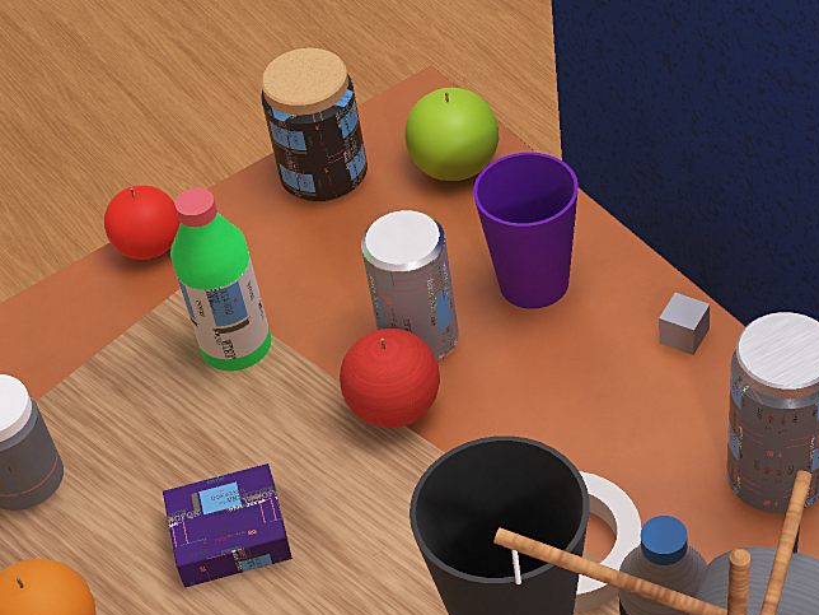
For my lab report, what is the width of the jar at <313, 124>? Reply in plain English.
Something like 0.08 m.

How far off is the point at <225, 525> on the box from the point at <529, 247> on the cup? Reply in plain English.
0.33 m

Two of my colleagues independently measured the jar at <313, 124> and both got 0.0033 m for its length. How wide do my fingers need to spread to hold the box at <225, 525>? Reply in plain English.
0.08 m or so.

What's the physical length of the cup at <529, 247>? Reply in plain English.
Maybe 0.13 m.

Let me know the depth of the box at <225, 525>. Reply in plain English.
The camera is 1.32 m from the box at <225, 525>.

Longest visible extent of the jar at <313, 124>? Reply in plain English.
It looks closer to 0.13 m, so I'd double-check that 0.0033 m.

